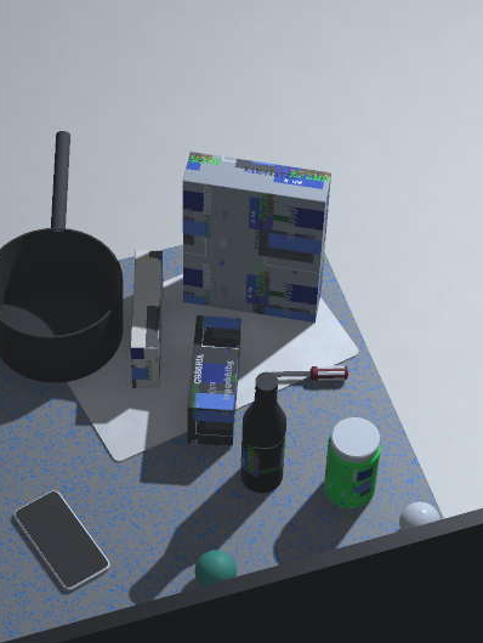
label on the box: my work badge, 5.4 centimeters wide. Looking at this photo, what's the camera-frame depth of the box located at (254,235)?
Relative to the camera, the box located at (254,235) sits at a depth of 281 centimeters.
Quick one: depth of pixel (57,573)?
The range from the camera to pixel (57,573) is 267 centimeters.
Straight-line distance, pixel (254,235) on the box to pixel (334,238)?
As the crow flies, pixel (254,235) on the box to pixel (334,238) is 104 centimeters.
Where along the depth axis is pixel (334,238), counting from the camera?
Pixel (334,238) has a depth from the camera of 383 centimeters.
